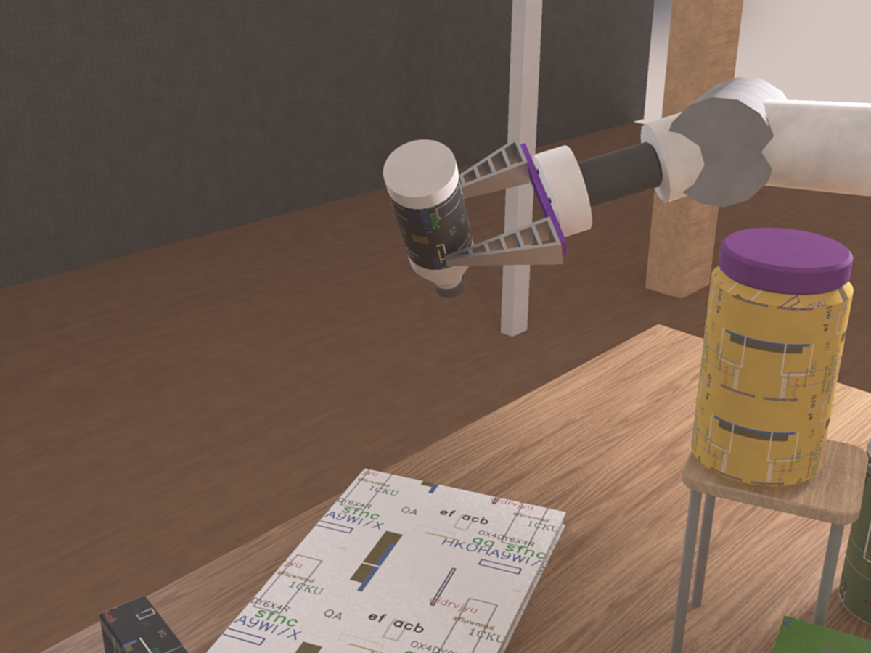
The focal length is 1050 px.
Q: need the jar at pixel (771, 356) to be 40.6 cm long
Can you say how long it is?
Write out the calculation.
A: Distance from the camera ≈ 58.3 cm
Endpoints: (745, 486), (792, 229)
Span in pixels = √((792 − 745)² + (486 − 229)²) = 261 px
Real span = distance from the camera × span in pixels ÷ focal length = 58.3 × 261 ÷ 1050 = 14.5 cm
